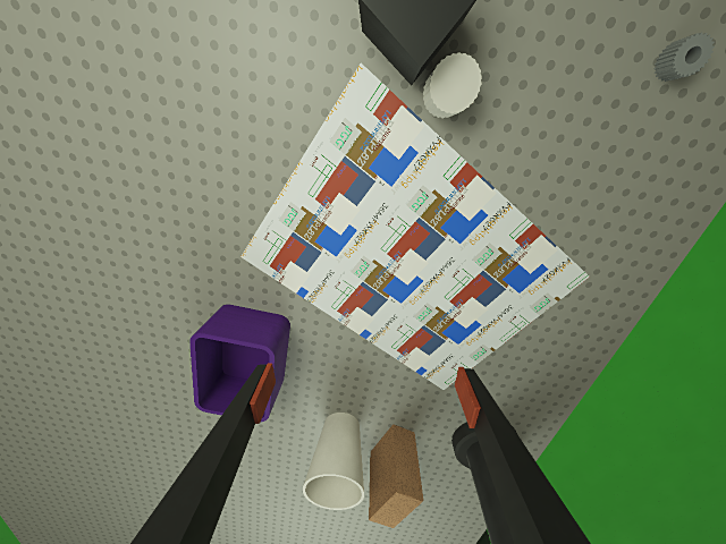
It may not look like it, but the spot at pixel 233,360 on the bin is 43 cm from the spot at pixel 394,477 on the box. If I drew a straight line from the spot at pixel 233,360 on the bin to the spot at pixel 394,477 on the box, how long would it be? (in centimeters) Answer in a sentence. The spot at pixel 233,360 on the bin and the spot at pixel 394,477 on the box are 43 cm apart.
